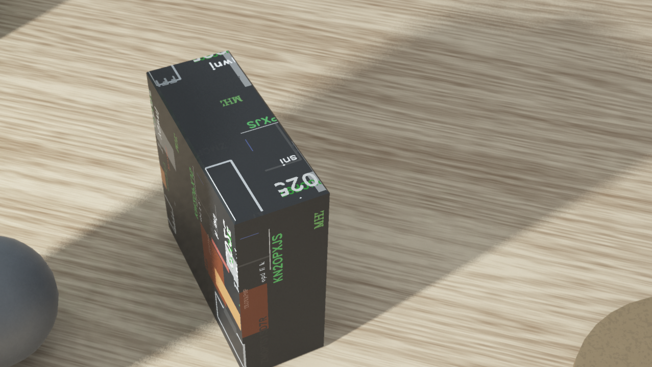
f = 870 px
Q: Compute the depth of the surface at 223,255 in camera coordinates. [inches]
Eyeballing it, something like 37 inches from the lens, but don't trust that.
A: About 10 inches.
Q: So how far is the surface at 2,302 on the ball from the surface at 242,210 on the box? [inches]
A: Around 3.2 inches.
